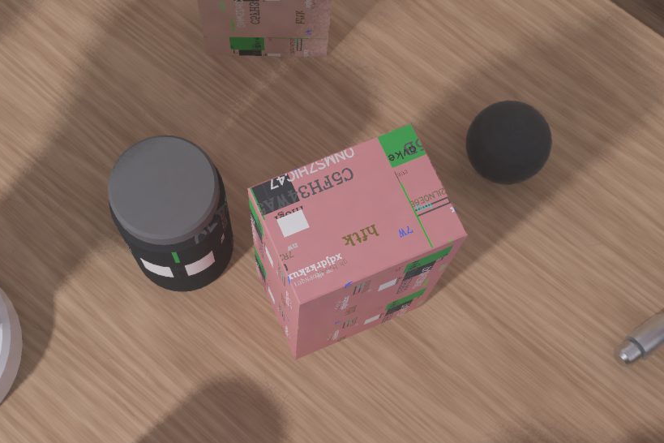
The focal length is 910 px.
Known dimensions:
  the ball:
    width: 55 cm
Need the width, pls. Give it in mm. I think there's been a mix-up: it looks like 55mm, not 55 cm.
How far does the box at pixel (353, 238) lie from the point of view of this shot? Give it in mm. It's about 459mm away.
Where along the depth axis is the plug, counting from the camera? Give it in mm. I'd say 590mm.
